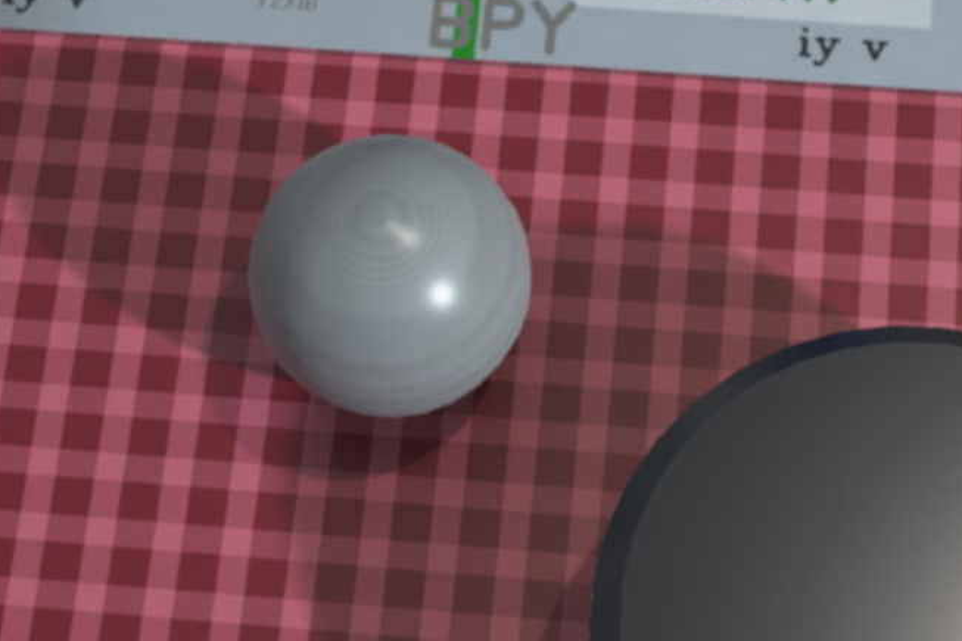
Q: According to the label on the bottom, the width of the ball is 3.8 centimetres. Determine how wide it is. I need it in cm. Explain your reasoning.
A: True size ≈ 3.8 cm, as given
So the width is 3.8 cm.
